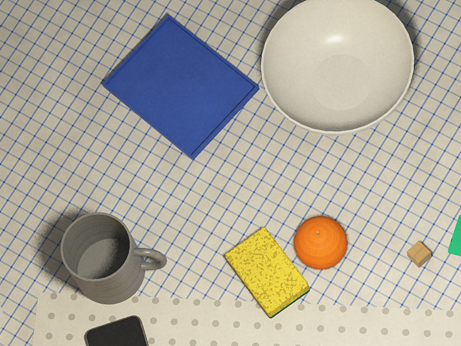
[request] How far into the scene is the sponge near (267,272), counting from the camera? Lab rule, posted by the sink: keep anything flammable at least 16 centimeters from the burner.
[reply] ~267 centimeters
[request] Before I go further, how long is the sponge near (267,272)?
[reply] ~10 centimeters
